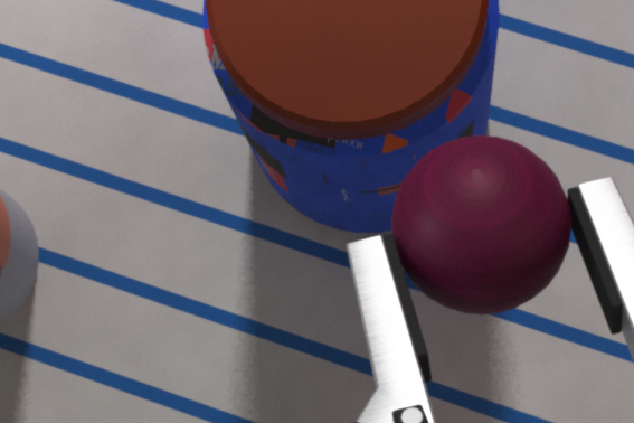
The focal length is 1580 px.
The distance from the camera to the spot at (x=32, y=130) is 60 cm.
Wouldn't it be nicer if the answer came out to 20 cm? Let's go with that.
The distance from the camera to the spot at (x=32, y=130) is 60 cm.
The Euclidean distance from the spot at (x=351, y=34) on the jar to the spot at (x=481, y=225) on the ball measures 11 cm.
